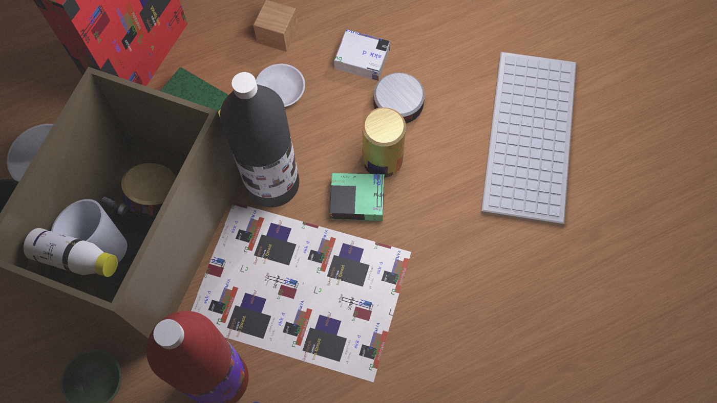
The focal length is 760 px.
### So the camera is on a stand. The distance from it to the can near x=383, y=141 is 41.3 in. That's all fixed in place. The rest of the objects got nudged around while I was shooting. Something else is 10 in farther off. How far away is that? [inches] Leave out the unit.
51.3

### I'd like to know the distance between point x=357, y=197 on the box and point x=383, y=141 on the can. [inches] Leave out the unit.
4.2

